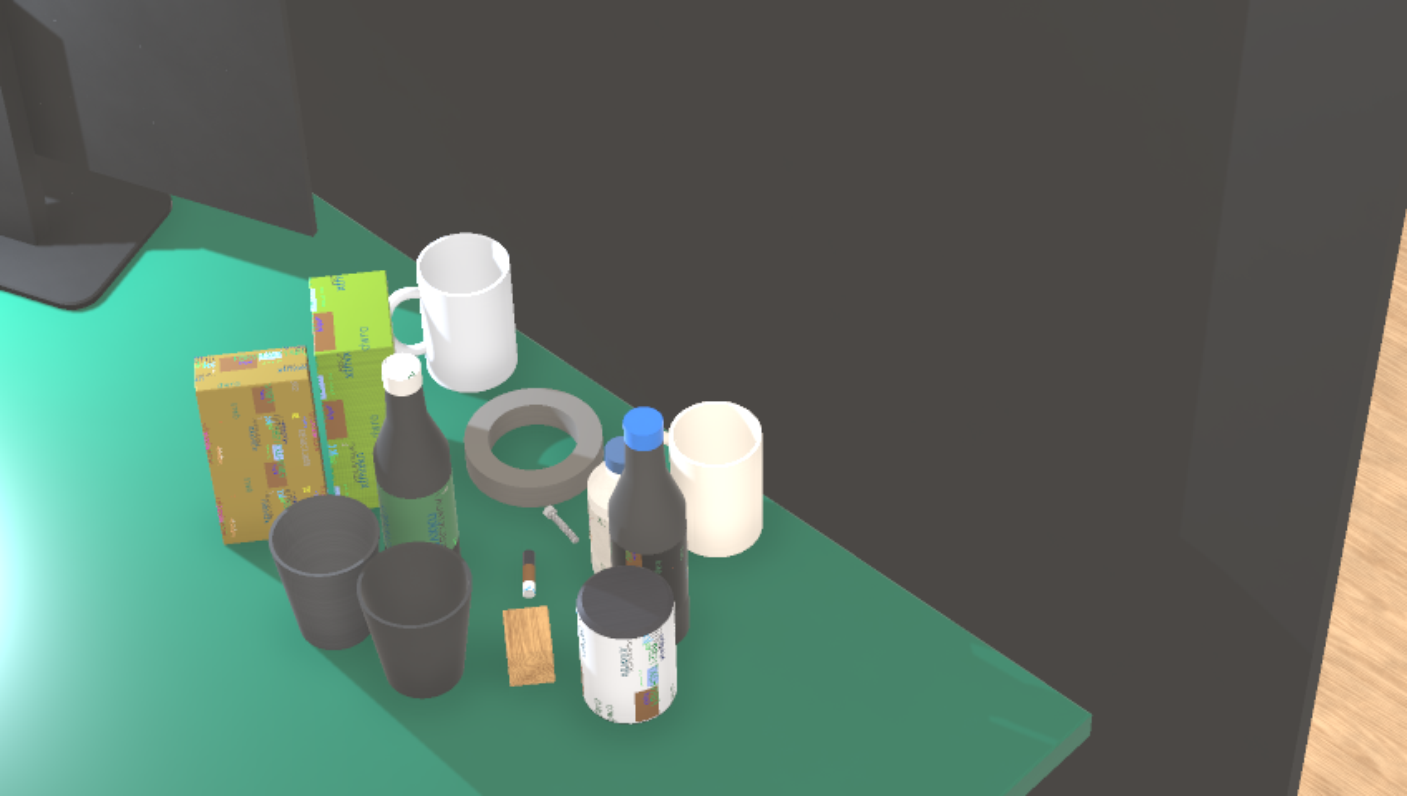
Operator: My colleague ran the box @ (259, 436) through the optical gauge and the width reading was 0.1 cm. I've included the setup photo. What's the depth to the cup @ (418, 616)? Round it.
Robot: Approx. 2.5m.
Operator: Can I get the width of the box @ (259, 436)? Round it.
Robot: I think there's been a mix-up: it looks like 0.1m, not 0.1 cm.
